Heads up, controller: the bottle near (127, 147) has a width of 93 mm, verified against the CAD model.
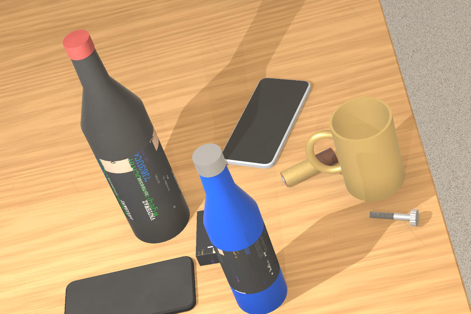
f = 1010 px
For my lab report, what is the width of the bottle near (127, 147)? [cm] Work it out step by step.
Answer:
Physical span ≈ 9.3 cm (given)
No estimate is needed, so the answer is 9.3 cm.
